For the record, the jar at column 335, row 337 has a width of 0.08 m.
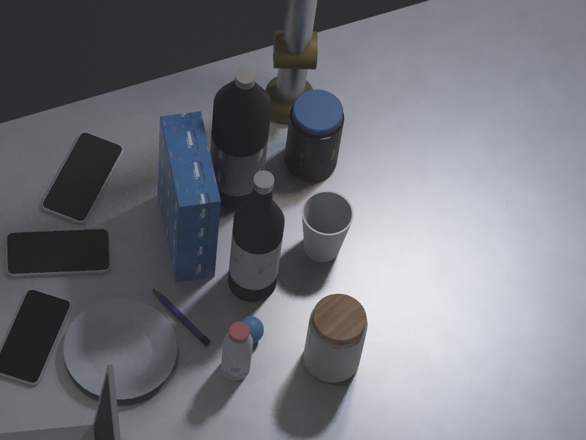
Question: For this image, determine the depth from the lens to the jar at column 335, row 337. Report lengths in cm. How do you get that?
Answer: Physical span = 8.0 cm, as given
Opposite edges: (307, 331), (363, 344)
Apparent span = √((363 − 307)² + (344 − 331)²) = 57 px
Focal length ≈ 2000 px
Distance from the camera = focal length × physical span / apparent span = 2000 × 8.0 / 57 = 280.7 cm
